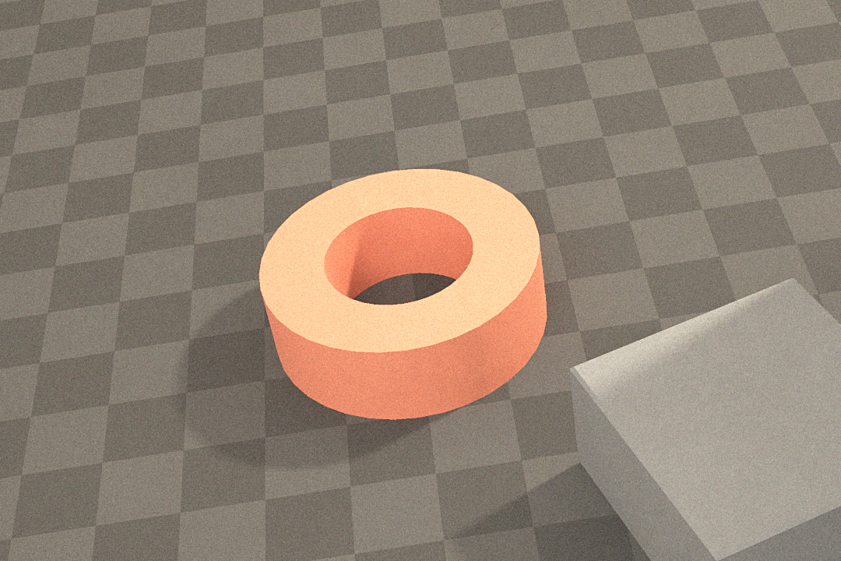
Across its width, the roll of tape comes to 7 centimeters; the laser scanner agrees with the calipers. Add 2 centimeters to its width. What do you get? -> That comes to 9 centimeters.
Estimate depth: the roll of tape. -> Depth: 37 centimeters.
